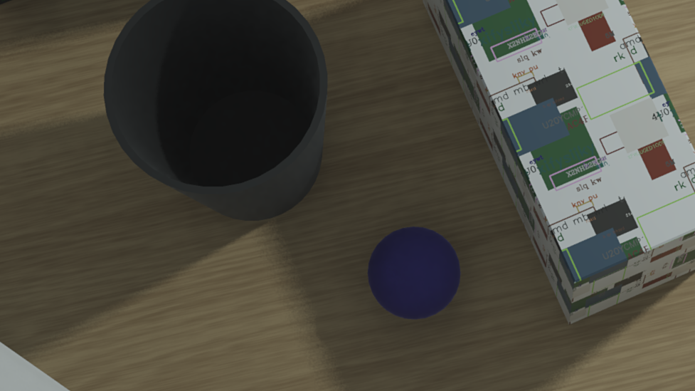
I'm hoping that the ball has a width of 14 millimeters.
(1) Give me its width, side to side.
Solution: around 39 millimeters
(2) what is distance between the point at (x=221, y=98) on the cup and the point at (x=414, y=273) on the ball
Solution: around 128 millimeters
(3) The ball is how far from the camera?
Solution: around 826 millimeters
